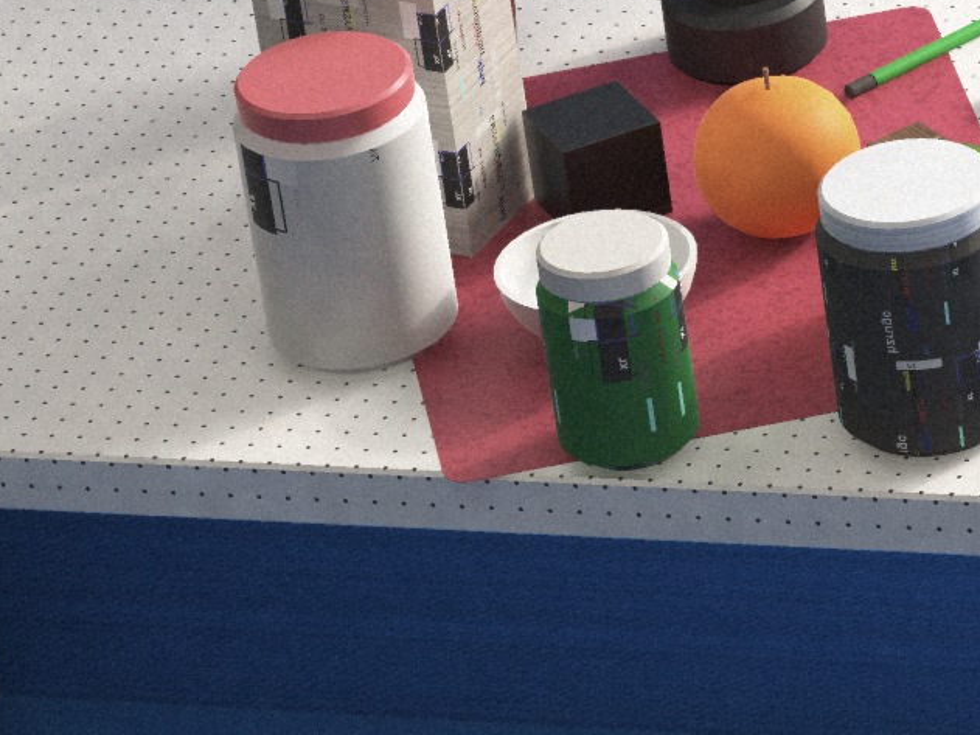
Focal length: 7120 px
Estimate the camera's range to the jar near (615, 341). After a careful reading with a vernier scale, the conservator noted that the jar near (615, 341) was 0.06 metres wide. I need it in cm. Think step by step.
True size ≈ 6.0 cm (as stated)
Endpoints: (545, 350), (685, 330)
Size in pixels = √((685 − 545)² + (350 − 330)²) = 141 px
Distance = focal length × true size ÷ size in pixels = 7120 × 6.0 ÷ 141 = 303.0 cm
